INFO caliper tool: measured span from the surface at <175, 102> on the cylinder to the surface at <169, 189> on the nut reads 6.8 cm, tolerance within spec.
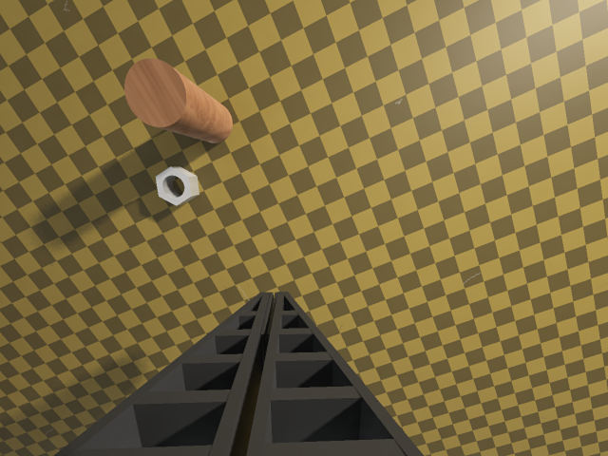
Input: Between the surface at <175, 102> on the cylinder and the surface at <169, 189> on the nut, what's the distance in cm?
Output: 6.8 cm
